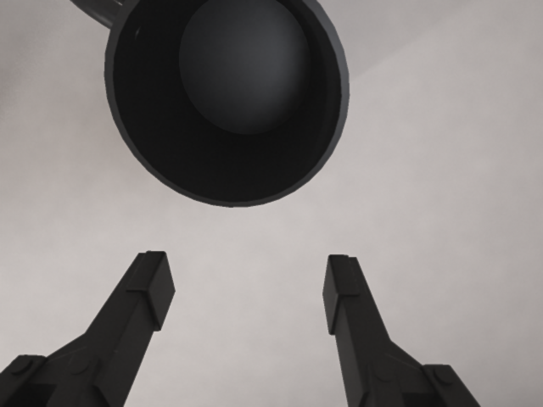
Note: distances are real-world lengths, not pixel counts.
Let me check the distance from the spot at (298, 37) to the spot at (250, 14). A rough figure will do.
3 cm
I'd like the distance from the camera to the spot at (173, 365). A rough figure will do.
38 cm
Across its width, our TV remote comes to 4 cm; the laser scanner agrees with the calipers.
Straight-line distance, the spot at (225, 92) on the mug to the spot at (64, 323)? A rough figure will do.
33 cm
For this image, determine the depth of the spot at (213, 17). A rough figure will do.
18 cm
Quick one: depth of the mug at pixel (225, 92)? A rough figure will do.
20 cm
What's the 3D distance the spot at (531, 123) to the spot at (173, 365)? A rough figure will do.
45 cm
